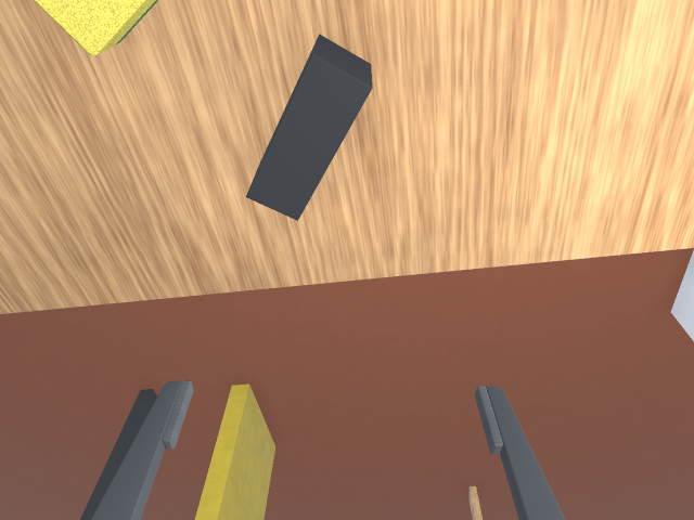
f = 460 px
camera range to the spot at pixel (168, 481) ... 84.3 inches.
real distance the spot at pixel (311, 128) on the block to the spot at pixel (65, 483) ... 101.3 inches.
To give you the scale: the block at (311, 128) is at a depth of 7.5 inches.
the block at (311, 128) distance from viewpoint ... 7.5 inches.
